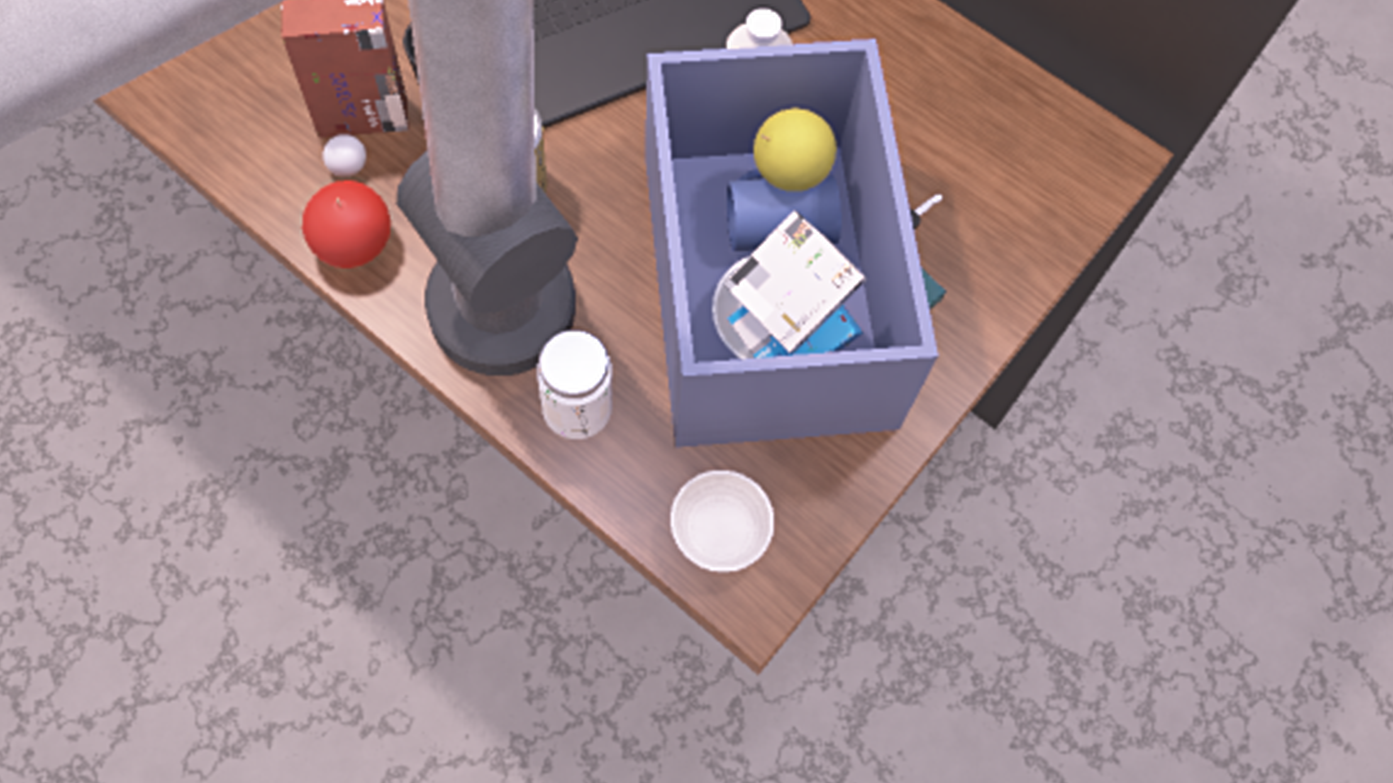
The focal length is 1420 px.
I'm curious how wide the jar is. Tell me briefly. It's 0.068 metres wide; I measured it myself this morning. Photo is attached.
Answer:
You said it's 0.068 metres.
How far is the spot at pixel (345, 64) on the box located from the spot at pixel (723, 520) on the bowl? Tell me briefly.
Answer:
I get 0.617 metres.
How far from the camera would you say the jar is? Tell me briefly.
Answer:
The camera is 1.352 metres from the jar.
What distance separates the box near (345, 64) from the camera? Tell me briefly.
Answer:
Depth: 1.501 metres.
